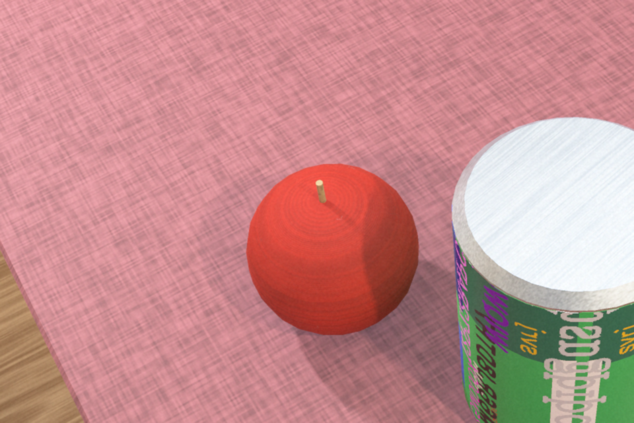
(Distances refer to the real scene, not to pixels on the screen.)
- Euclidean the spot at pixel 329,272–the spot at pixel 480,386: 6.7 centimetres.
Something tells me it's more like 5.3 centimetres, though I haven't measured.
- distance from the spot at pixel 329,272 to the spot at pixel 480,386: 6.7 centimetres.
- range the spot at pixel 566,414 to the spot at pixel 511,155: 8.7 centimetres.
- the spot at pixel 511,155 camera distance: 37.2 centimetres.
